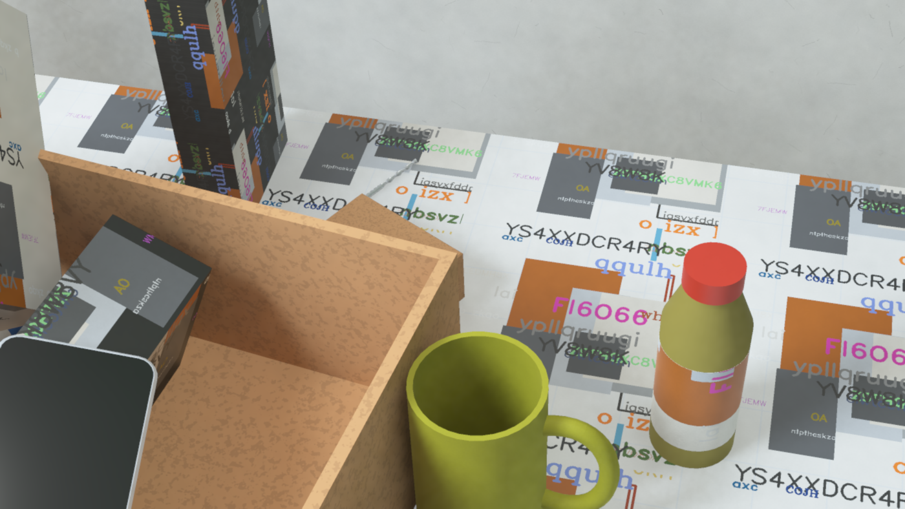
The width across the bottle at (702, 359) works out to 4 cm.
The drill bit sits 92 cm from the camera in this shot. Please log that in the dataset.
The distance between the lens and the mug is 72 cm.
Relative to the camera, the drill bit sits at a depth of 92 cm.
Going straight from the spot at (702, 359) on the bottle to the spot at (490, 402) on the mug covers 11 cm.
